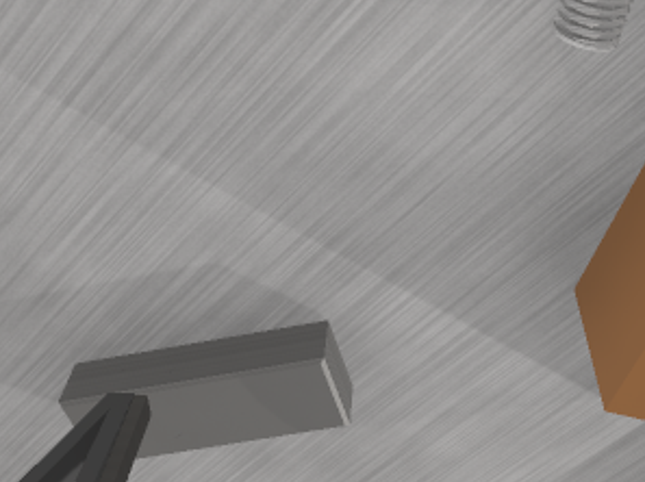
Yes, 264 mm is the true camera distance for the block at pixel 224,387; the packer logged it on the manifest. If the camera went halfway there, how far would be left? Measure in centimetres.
13.2
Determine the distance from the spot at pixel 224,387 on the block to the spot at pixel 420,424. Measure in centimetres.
7.3
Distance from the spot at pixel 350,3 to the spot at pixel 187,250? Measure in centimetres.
9.3
